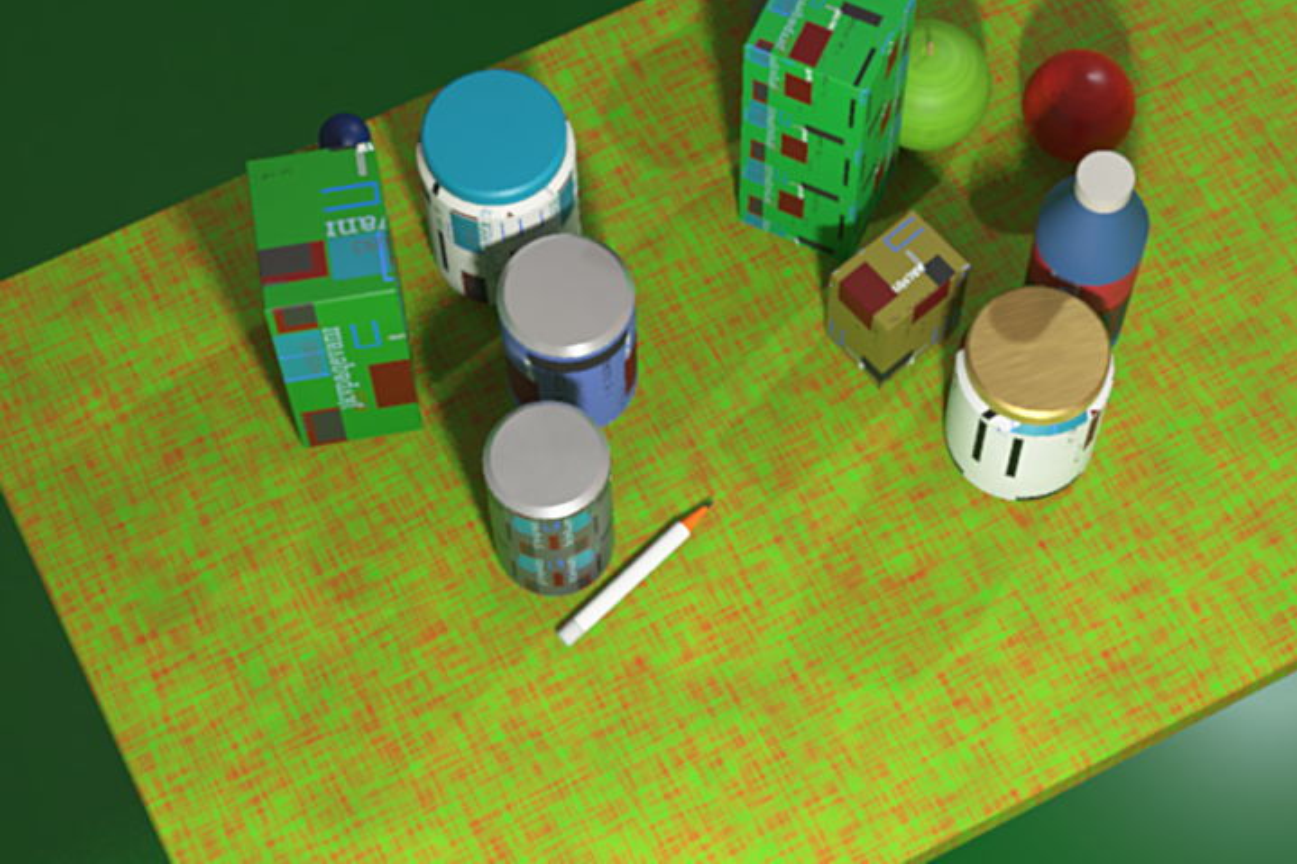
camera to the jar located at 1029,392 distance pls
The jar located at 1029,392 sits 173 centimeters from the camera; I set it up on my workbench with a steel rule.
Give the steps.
Depth = 173.0 cm (from the question)
Answer: 173.0 cm
